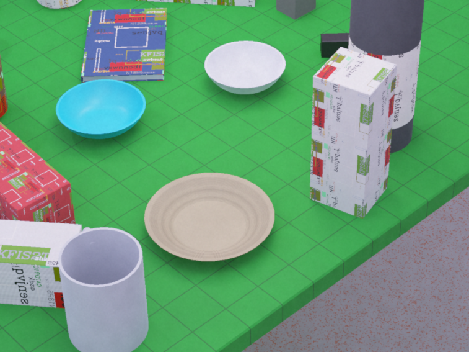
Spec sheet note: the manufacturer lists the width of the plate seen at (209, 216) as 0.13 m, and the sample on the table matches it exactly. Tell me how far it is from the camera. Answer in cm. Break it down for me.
Actual size = 13.0 cm (given)
Edges: (144, 216), (274, 216)
Size in pixels = 274 − 144 = 130 px
Focal length ≈ 1220 px
Distance = focal length × actual size / size in pixels = 1220 × 13.0 / 130 = 122.0 cm
